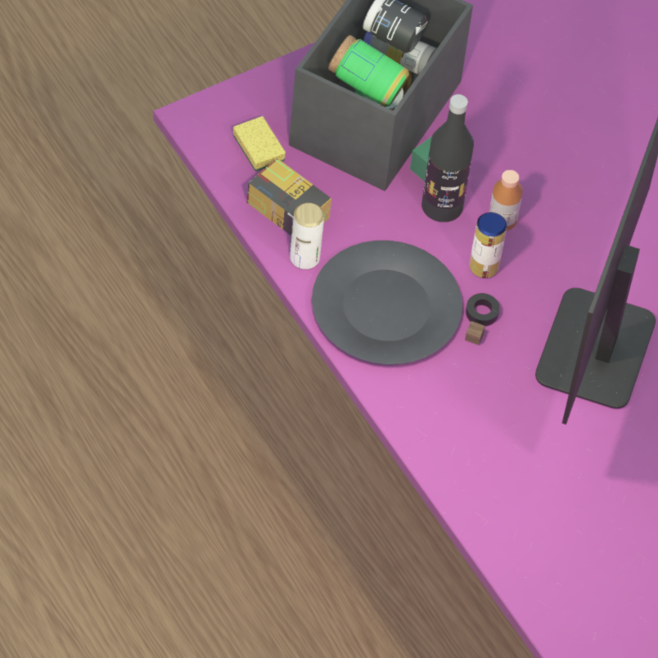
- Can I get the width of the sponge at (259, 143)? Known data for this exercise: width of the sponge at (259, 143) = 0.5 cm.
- That 0.5 cm doesn't fit this picture. I'd estimate 7 cm.
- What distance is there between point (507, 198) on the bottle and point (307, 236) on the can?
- 37 cm
